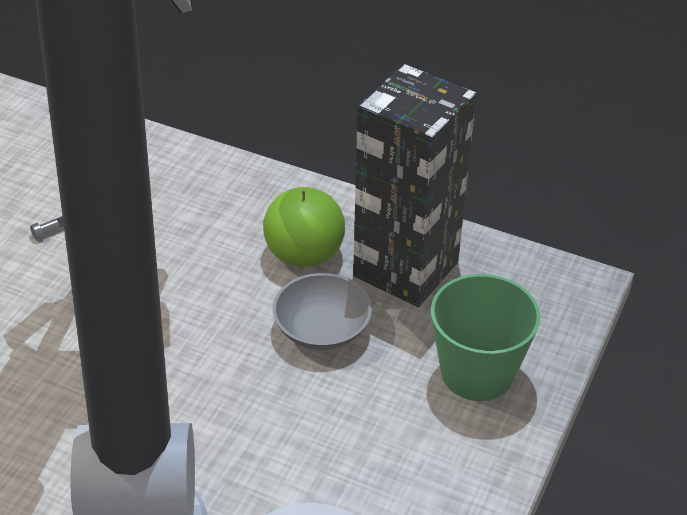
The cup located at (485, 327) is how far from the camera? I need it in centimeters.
110.3

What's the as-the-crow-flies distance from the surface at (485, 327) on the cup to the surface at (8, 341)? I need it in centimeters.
42

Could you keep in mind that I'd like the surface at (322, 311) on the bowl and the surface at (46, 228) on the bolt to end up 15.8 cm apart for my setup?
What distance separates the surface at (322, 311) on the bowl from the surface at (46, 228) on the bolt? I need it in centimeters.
28.3

